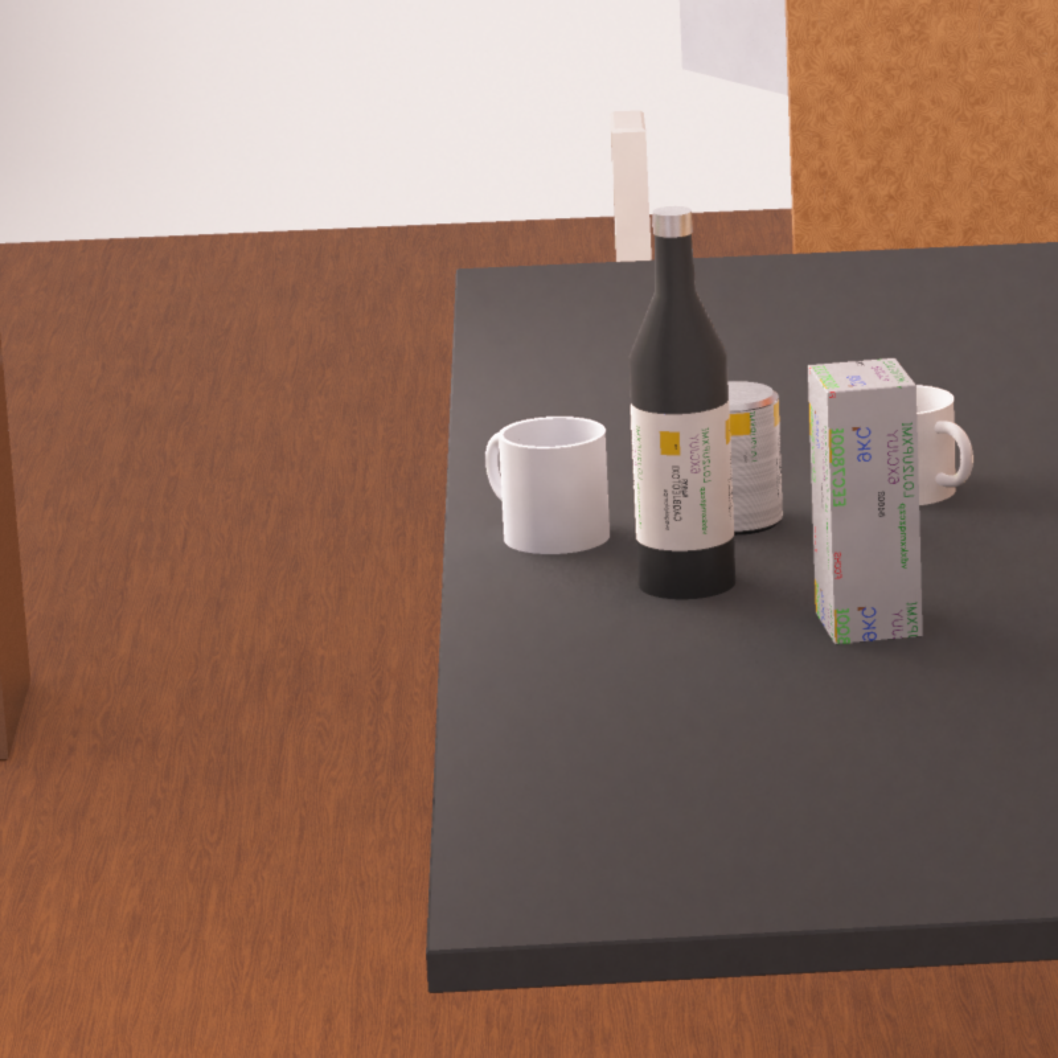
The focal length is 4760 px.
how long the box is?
0.21 m
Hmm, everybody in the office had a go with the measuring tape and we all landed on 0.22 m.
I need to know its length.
0.22 m
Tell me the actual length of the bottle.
0.32 m
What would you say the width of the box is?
0.08 m
